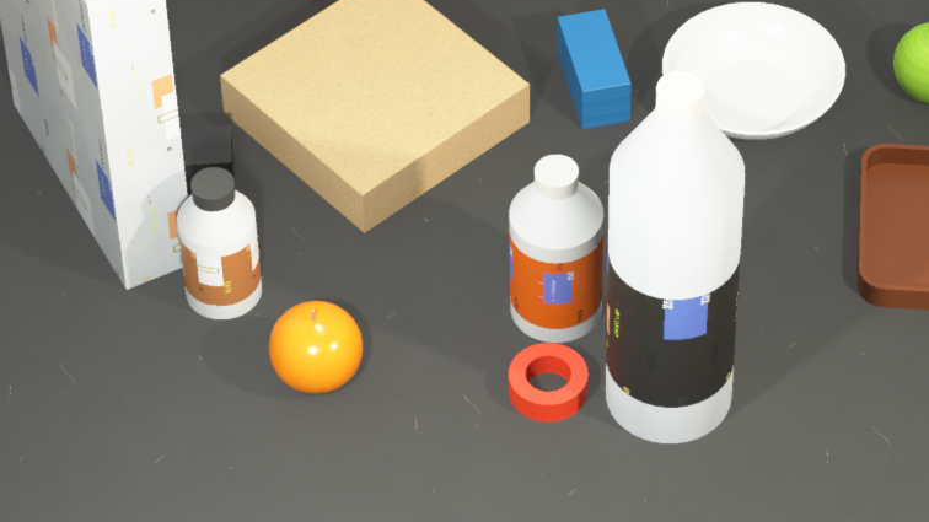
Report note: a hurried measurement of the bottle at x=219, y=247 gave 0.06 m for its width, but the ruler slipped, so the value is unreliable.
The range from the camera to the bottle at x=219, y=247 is 2.48 m.
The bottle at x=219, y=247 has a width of 0.05 m.
